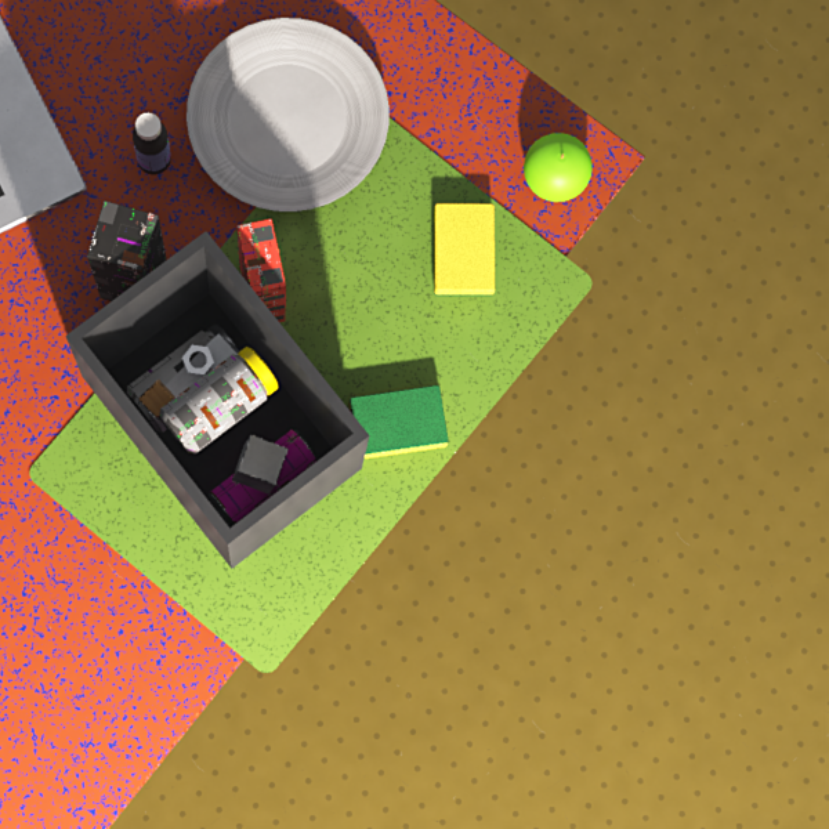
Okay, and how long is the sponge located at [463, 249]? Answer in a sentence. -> The overall length of the sponge located at [463, 249] works out to 0.12 m.
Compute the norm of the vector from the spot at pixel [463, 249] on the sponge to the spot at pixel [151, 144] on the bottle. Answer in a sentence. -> From the spot at pixel [463, 249] on the sponge to the spot at pixel [151, 144] on the bottle it is 0.4 m.
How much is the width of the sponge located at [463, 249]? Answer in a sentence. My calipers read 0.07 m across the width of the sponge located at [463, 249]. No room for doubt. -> In reality, the sponge located at [463, 249] is 0.07 m wide.
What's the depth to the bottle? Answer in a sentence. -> The distance between the lens and the bottle is 2.52 m.
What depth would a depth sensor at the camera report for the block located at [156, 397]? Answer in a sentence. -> The distance between the lens and the block located at [156, 397] is 2.41 m.
